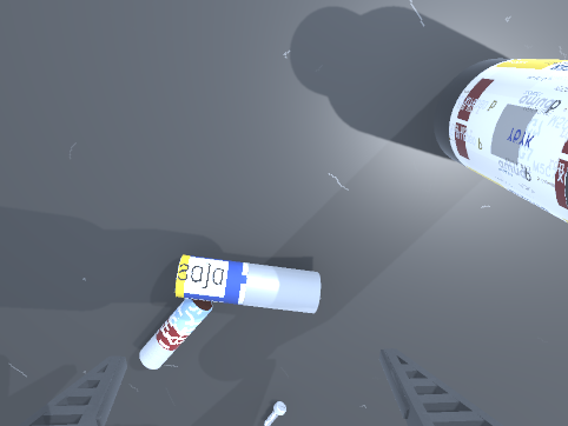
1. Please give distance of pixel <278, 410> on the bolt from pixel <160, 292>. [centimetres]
10.5 cm
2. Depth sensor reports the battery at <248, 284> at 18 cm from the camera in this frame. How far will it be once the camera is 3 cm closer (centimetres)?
15 cm
